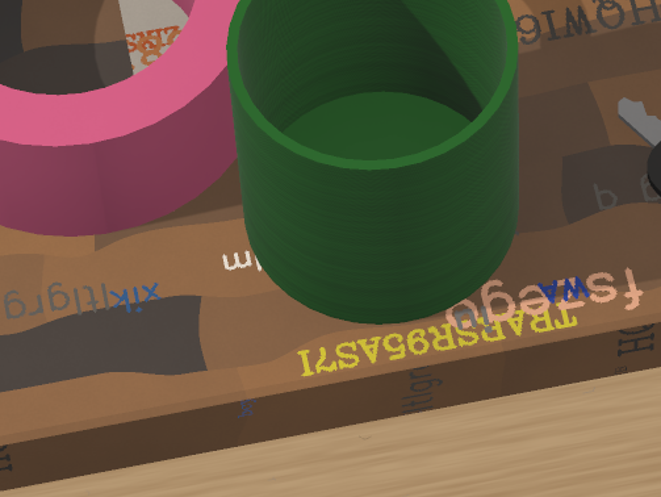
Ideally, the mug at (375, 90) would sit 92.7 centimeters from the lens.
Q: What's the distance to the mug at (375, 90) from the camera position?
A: 124.8 centimeters
